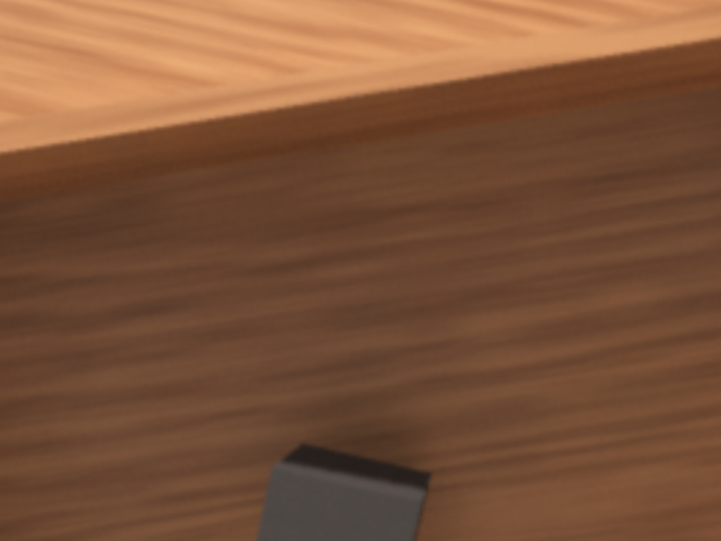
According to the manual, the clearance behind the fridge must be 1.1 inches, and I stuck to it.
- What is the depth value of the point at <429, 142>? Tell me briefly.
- Relative to the camera, the point at <429, 142> sits at a depth of 10.8 inches.
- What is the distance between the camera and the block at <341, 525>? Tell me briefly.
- Relative to the camera, the block at <341, 525> sits at a depth of 9.3 inches.
